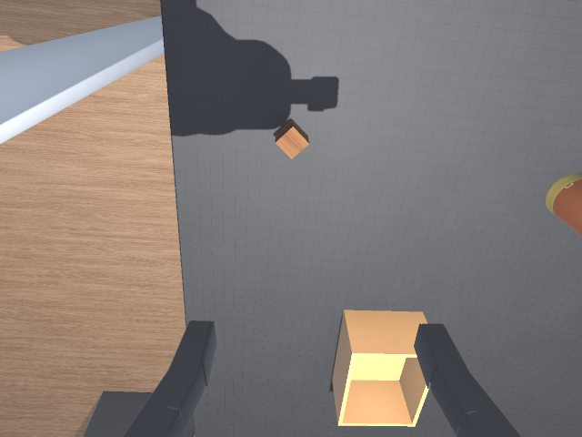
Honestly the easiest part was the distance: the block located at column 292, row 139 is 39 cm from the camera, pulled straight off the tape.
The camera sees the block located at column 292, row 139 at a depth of 39 cm.
